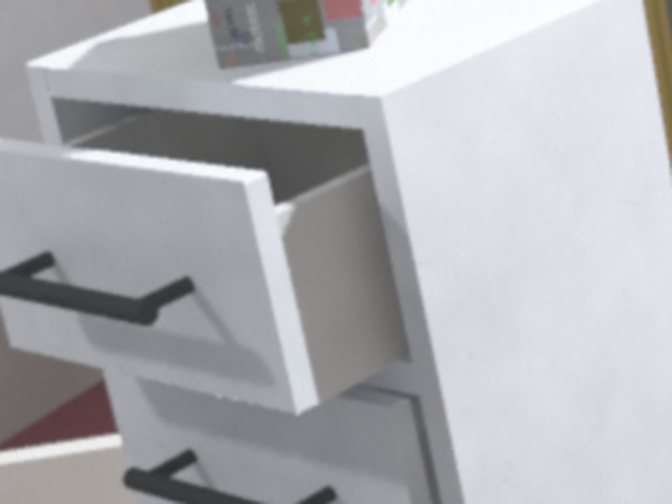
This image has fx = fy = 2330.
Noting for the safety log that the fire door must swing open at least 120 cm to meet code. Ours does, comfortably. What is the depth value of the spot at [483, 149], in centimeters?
100.1
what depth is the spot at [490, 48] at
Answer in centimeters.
99.7
